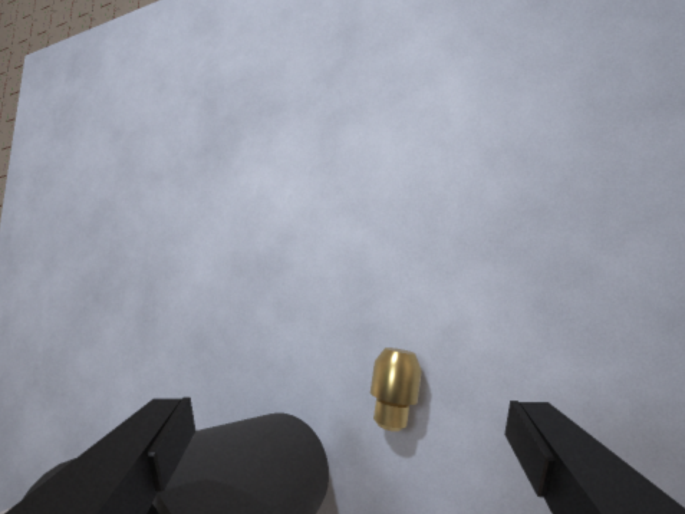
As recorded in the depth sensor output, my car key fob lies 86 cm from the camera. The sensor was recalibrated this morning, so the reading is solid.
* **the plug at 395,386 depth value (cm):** 16.3
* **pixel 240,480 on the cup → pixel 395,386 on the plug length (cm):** 7.4
